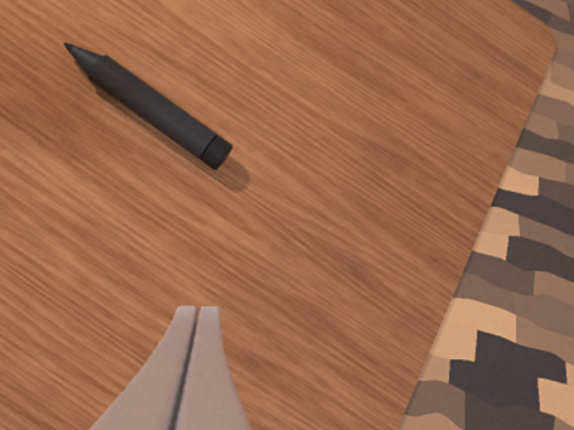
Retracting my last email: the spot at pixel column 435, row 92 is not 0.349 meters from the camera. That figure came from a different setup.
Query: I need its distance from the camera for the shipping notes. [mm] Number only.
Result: 358
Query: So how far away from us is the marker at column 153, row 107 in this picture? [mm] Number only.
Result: 276
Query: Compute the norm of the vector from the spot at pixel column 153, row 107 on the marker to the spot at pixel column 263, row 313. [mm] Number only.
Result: 118
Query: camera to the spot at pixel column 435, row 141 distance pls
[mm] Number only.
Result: 345
